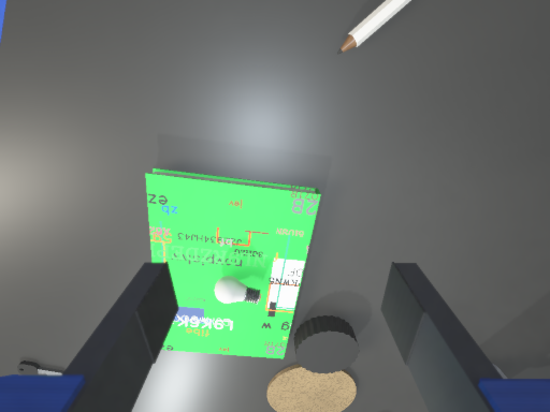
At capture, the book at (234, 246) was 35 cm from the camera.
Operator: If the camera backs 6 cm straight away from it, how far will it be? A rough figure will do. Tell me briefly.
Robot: That comes to 41 cm.
